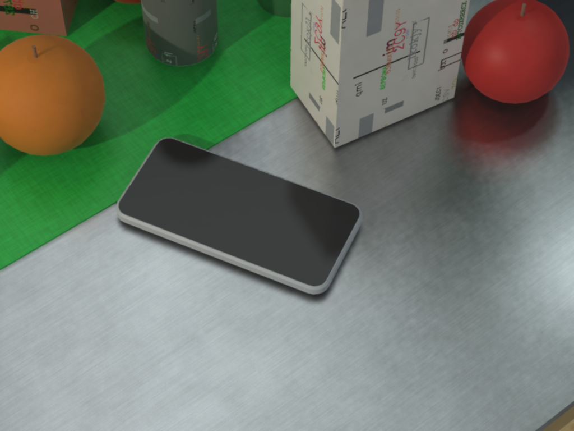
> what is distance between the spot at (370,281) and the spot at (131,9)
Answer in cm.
29.4
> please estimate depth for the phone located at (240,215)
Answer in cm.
89
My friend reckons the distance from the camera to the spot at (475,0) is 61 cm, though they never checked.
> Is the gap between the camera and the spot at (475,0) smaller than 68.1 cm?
No.
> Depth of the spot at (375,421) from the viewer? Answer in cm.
81.4
